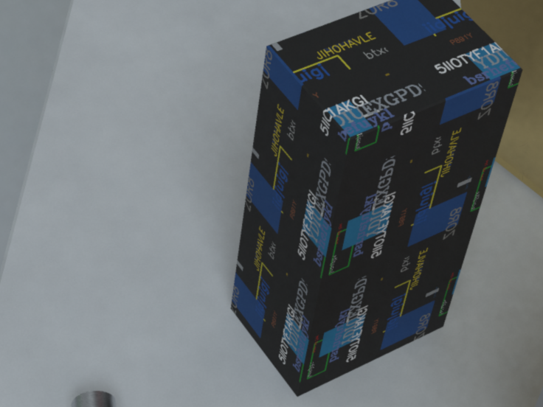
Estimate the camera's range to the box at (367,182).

Roughly 65.6 centimetres.

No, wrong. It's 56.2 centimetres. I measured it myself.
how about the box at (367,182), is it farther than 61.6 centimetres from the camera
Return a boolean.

False

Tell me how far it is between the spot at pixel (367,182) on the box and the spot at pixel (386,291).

Roughly 8.1 centimetres.

